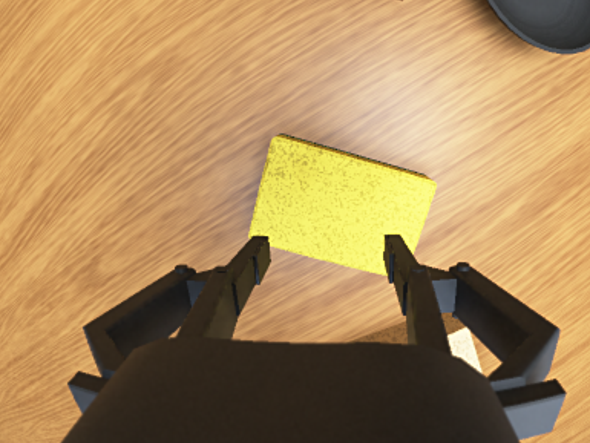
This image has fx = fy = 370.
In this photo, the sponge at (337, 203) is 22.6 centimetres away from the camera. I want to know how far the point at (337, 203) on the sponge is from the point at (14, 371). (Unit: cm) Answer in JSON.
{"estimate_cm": 47.5}

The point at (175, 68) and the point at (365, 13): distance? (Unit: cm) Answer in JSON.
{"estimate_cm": 13.7}

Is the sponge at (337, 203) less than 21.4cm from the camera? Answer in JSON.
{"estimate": false}

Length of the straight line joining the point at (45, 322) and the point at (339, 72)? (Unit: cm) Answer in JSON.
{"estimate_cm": 37.6}

